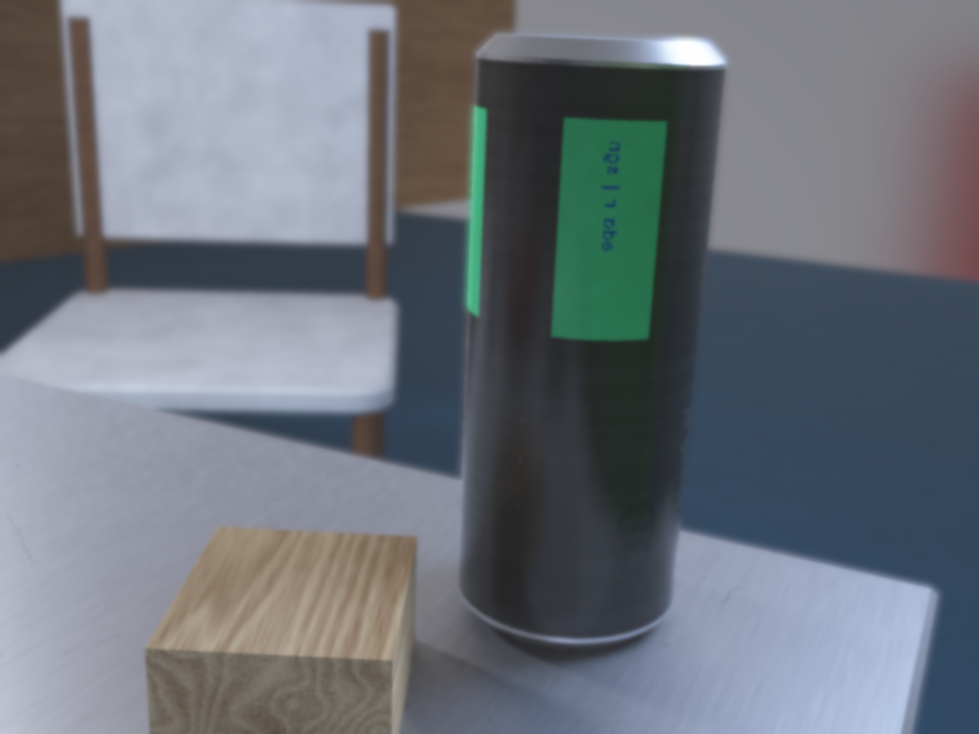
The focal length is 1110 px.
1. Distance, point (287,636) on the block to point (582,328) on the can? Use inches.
3
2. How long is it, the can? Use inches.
5
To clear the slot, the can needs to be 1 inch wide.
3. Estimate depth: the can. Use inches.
9
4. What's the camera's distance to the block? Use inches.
8
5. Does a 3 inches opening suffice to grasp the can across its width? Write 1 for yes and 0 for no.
1
